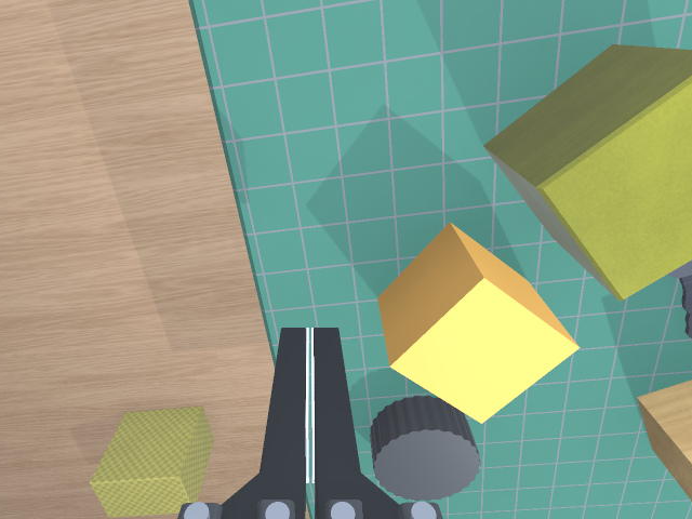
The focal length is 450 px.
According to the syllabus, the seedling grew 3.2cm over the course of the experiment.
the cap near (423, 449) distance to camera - 20cm.
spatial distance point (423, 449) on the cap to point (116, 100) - 110.4cm.
